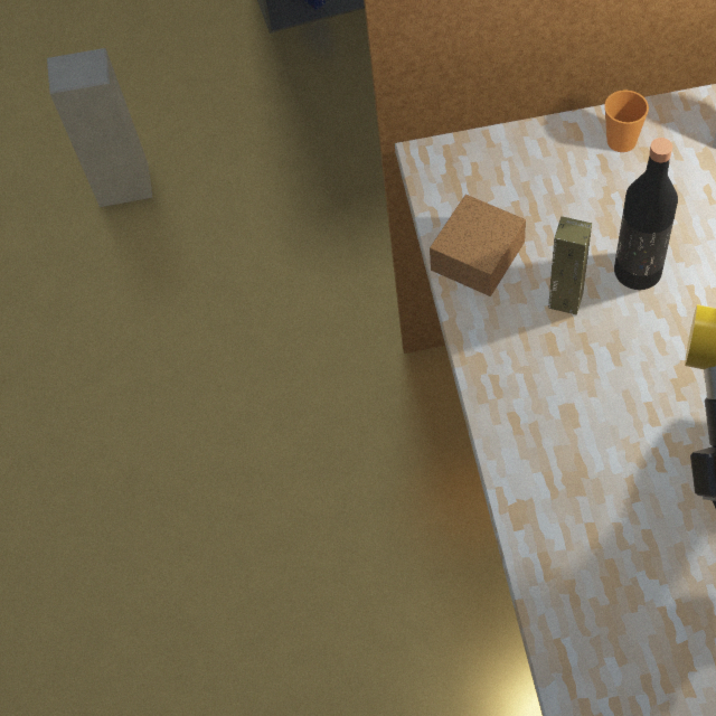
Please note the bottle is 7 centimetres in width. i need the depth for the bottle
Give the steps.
Real size = 7.0 cm (your figure)
Edges: (623, 209), (674, 217)
Size in the image = sqrt((674 - 623)^2 + (217 - 209)^2) = 52 px
Focal length: about 1250 px
Distance = focal length * real size / size in the image = 1250 * 7.0 / 52 = 168.3 cm
